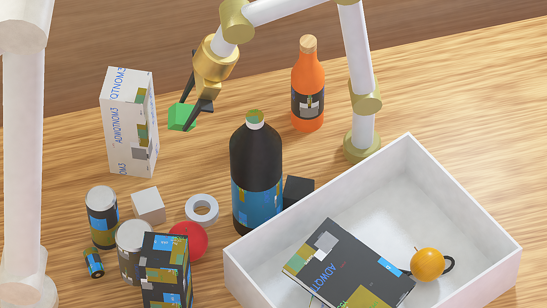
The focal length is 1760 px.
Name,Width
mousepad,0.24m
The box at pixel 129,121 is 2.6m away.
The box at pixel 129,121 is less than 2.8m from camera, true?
yep
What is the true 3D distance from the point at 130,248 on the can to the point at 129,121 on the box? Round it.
0.2m
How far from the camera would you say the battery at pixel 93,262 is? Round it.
2.6m
